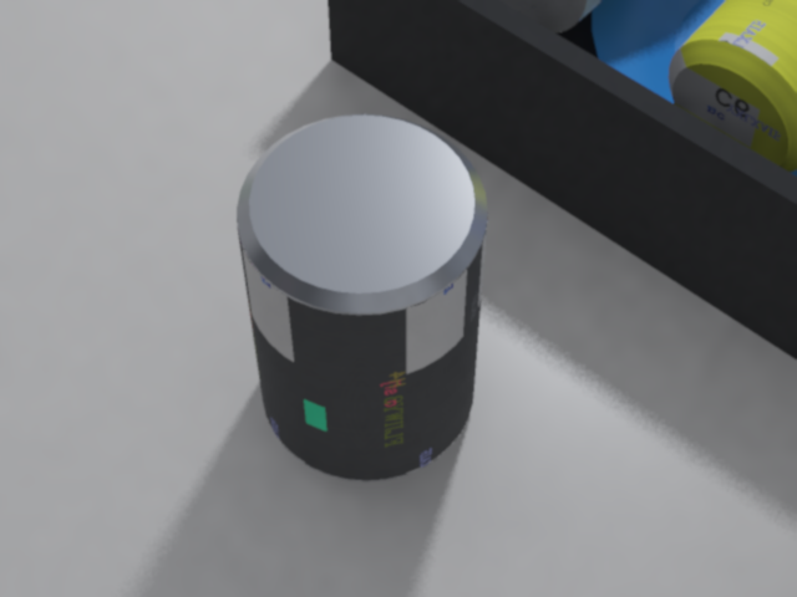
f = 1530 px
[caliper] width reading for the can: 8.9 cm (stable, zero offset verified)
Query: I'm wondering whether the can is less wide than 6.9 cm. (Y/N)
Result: N
